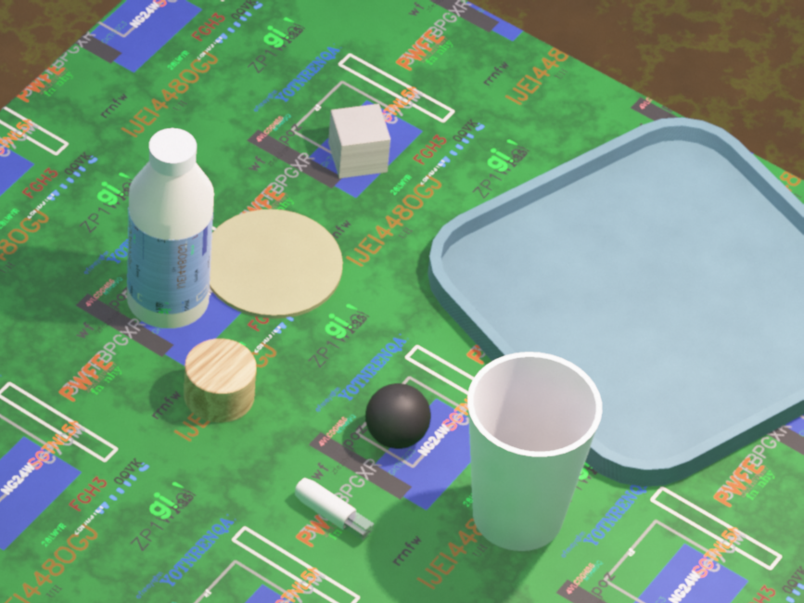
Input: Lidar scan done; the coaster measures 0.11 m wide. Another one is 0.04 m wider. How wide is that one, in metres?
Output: Going by the figure you gave, it's 0.15 m.
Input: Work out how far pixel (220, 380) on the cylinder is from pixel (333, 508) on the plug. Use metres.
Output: I get 0.15 m.
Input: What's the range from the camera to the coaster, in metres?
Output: 3.18 m.
